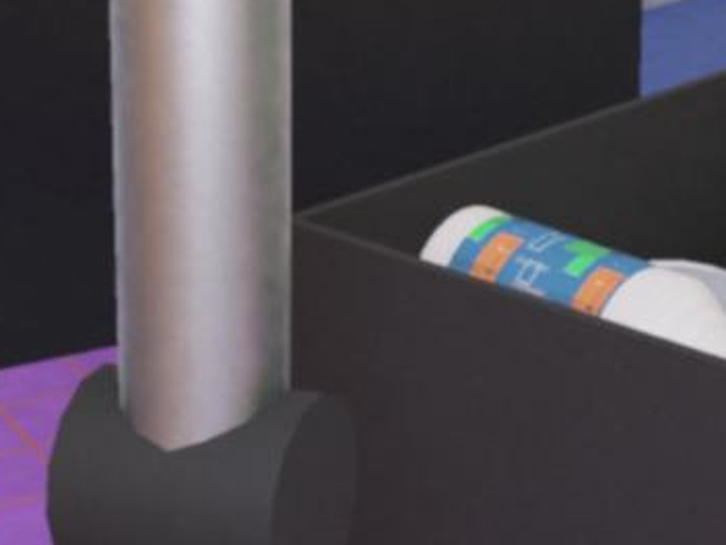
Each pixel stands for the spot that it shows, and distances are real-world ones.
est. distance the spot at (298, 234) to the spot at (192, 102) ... 25cm
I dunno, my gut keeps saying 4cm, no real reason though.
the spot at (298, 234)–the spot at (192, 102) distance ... 25cm
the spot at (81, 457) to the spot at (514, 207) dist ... 36cm
